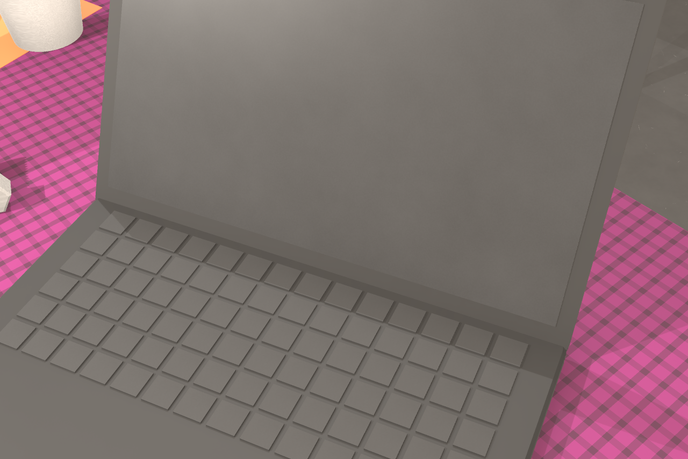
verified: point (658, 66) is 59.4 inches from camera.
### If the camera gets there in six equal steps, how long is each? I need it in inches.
That comes to 9.9 inches.

